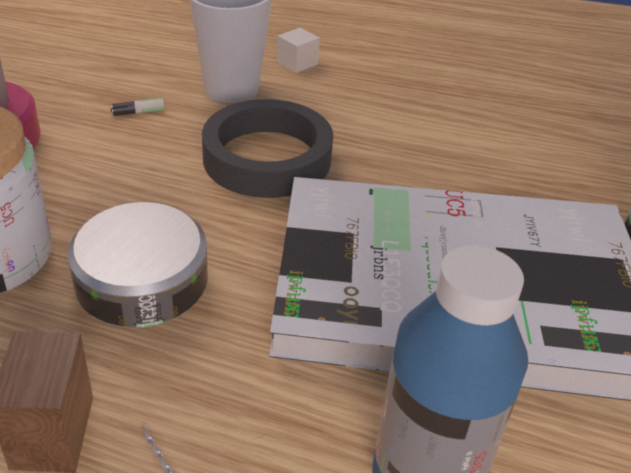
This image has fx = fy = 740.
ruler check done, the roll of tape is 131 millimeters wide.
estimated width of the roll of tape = 131 millimeters
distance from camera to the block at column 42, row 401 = 466 millimeters
